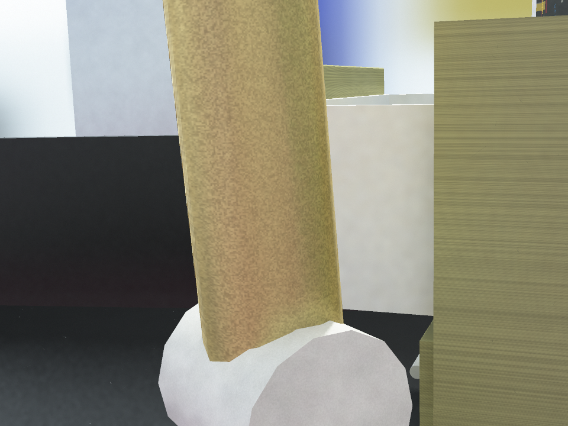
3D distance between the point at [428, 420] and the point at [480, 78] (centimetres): 20
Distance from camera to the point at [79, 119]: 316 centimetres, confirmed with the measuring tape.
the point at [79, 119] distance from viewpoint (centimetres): 316
